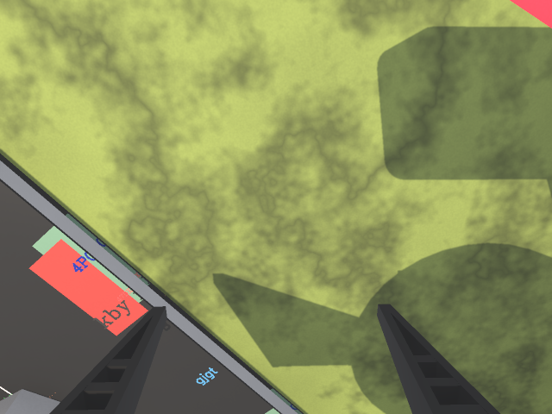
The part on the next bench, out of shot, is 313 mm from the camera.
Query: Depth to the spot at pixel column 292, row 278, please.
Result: 162 mm
